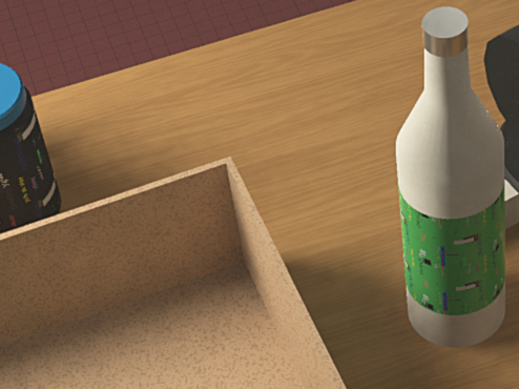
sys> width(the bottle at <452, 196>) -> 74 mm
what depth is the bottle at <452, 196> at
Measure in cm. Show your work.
Actual span = 7.4 cm (from the question)
Opposite edges: (398, 177), (504, 175)
Apparent span = sqrt((504 - 398)**2 + (177 - 175)**2) = 106 px
Focal length ~ 1730 px
Distance from the camera = focal length * actual span / apparent span = 1730 * 7.4 / 106 = 120.8 cm
